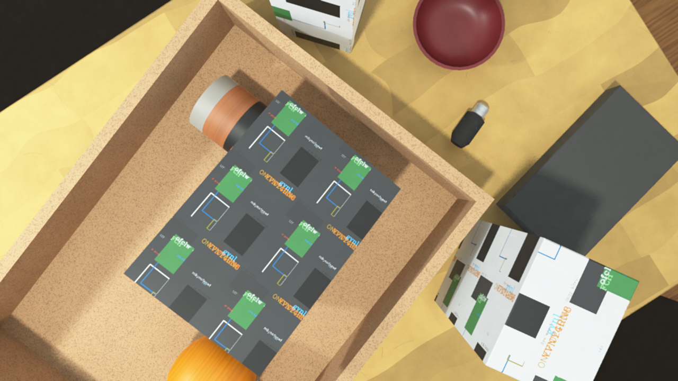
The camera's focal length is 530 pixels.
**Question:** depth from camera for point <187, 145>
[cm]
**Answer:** 52

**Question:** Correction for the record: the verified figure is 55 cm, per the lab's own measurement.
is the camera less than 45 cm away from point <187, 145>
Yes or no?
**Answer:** No.

